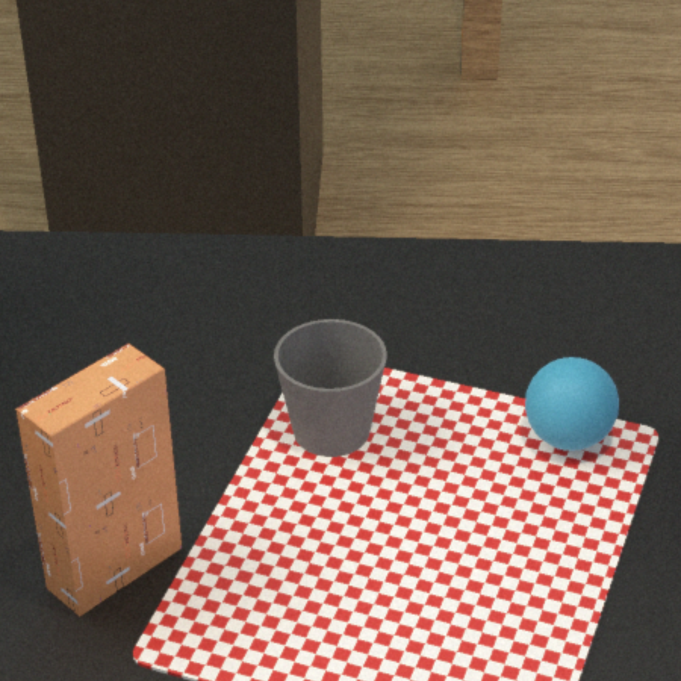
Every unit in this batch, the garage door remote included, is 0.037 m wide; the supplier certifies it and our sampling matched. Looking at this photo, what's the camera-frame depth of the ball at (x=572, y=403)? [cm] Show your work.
Real size ≈ 6.8 cm
Opposite edges: (539, 371), (604, 436)
Apparent size = √((604 - 539)² + (436 - 371)²) = 92 px
Focal length ≈ 1790 px
Depth = focal length · real size / apparent size = 1790 · 6.8 / 92 = 132.3 cm
